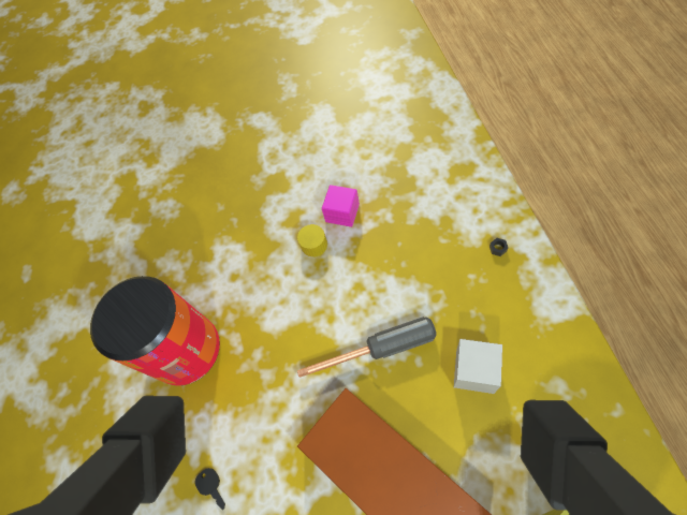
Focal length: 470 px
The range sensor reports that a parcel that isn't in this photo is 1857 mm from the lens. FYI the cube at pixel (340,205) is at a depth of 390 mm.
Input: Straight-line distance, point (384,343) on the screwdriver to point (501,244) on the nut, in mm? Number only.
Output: 129
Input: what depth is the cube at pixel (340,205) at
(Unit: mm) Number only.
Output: 390
